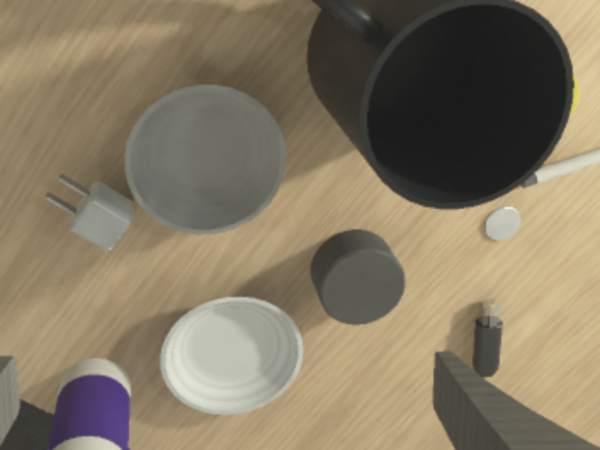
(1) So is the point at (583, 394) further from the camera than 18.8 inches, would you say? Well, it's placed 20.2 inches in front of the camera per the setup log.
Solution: Yes.
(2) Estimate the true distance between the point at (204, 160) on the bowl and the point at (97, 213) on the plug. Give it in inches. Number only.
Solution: 2.5
